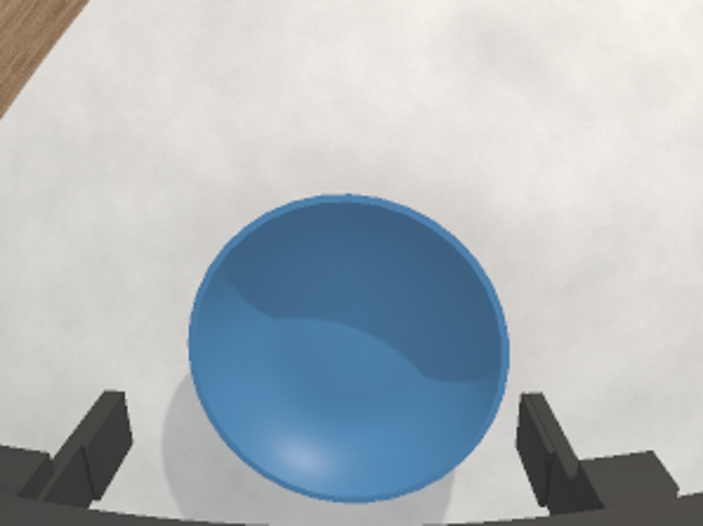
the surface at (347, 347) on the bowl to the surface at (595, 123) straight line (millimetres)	139
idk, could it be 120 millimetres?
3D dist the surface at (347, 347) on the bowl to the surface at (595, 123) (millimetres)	139
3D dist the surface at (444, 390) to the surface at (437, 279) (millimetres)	47
